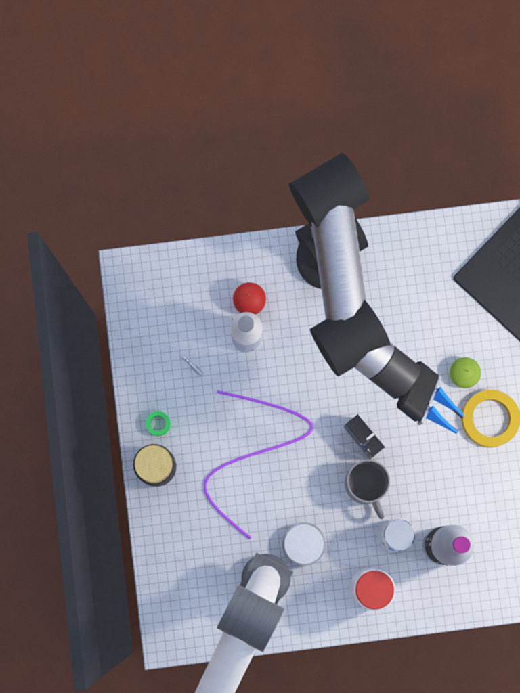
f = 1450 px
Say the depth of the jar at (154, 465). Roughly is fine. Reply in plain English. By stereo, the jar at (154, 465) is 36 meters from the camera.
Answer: Roughly 2.8 meters. The 36 meters figure must have the wrong number or unit.
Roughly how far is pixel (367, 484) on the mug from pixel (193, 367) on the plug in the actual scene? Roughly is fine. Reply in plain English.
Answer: Somewhere around 0.4 meters.
